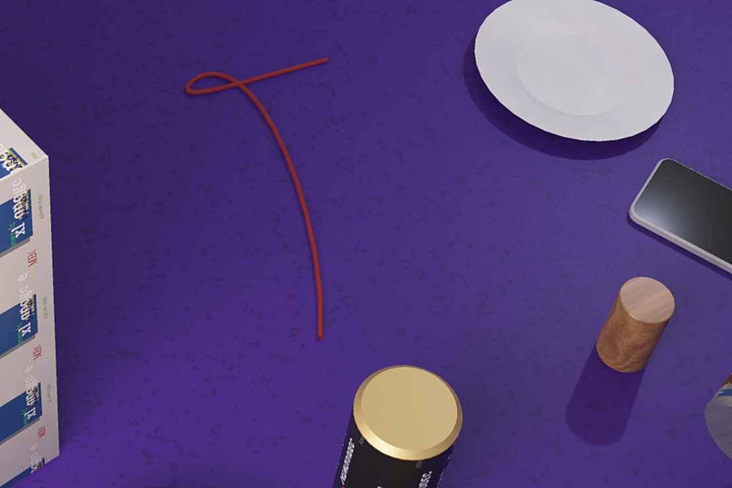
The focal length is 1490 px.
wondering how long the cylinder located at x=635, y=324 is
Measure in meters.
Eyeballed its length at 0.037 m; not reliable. 0.073 m
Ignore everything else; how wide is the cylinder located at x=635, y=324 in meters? 0.039 m
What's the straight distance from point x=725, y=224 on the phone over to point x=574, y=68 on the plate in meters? 0.195 m
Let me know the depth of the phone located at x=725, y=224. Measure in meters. 1.182 m
